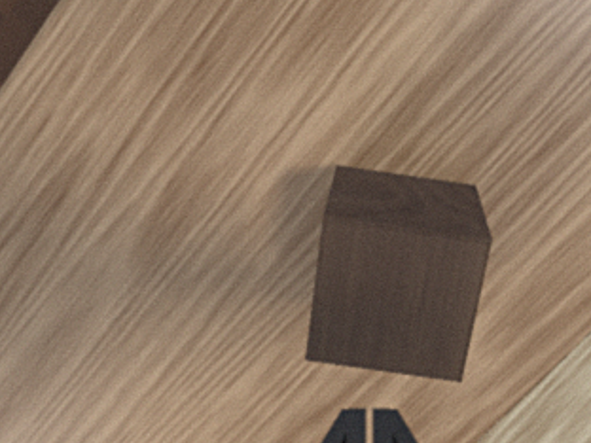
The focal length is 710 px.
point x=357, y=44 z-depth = 19 cm
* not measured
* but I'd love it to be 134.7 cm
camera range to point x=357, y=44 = 19 cm
